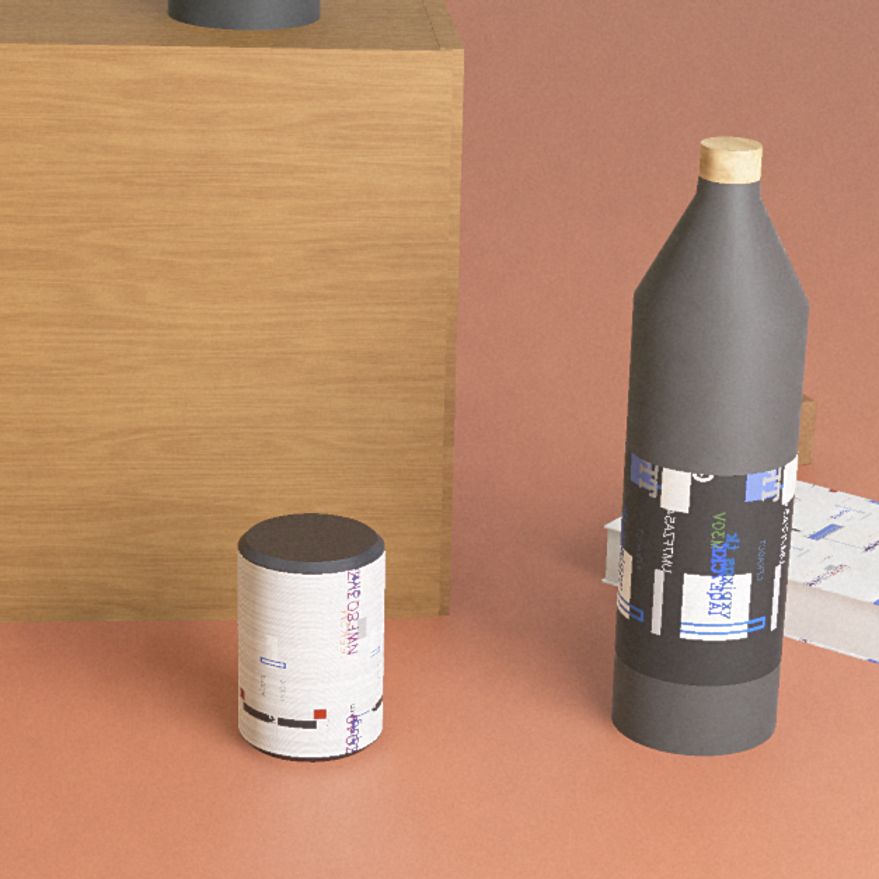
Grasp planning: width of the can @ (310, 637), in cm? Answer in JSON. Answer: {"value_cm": 7}
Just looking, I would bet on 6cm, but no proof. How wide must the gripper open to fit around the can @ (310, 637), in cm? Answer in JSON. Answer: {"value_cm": 7}
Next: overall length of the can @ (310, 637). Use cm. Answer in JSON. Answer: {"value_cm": 13}
